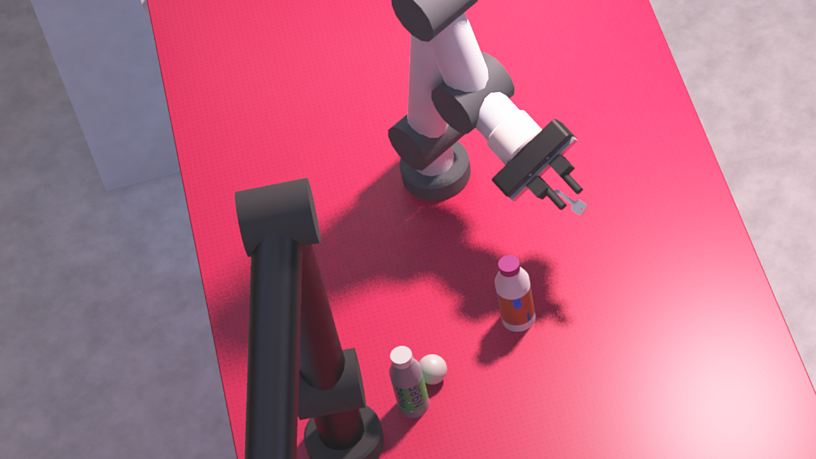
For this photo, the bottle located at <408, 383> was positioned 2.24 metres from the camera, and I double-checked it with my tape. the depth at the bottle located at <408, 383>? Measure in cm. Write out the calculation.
Depth ~ 224.0 cm (as stated)
Answer: 224.0 cm
